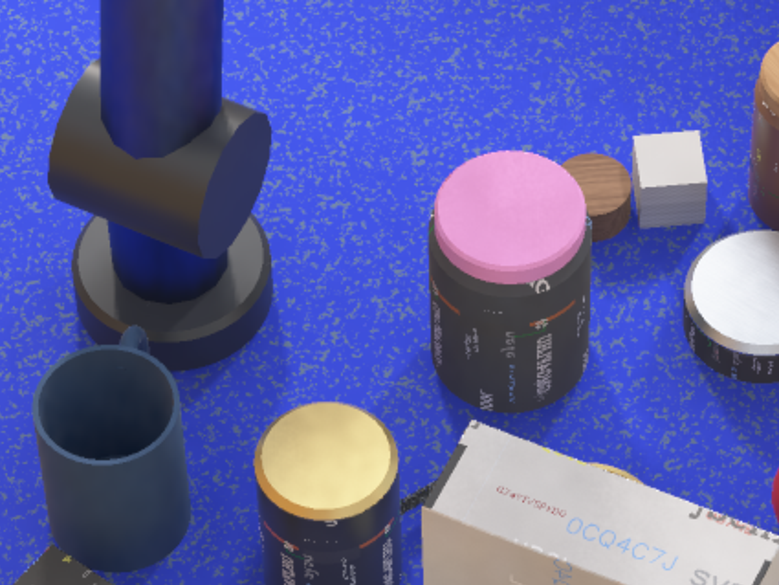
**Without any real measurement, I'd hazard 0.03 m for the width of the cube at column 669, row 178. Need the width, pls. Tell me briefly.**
Just about 0.04 m.

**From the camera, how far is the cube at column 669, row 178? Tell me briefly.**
Its depth is about 2.54 m.

